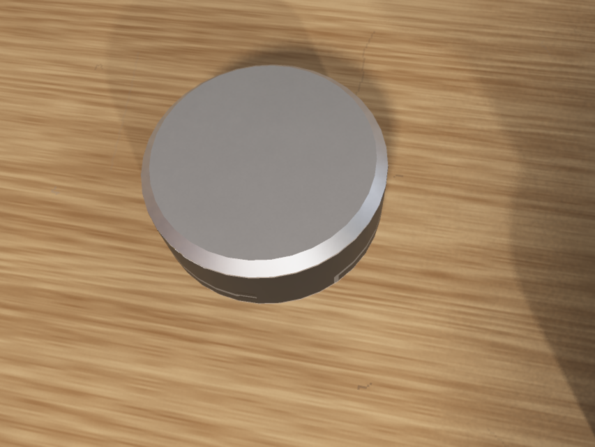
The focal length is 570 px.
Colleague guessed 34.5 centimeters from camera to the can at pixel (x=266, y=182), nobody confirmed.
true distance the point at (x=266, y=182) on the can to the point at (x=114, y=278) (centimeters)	7.2
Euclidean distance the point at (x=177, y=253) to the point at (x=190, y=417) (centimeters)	5.5
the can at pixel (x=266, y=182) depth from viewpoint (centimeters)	18.8
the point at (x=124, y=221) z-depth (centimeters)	22.5
